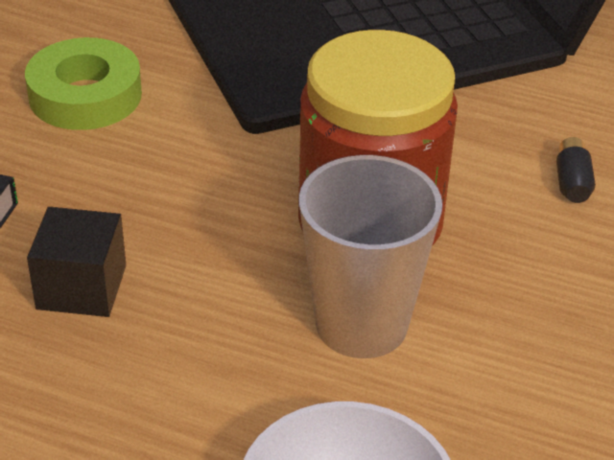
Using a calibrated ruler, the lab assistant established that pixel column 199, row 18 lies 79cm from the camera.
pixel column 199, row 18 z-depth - 79cm
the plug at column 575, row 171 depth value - 68.1cm
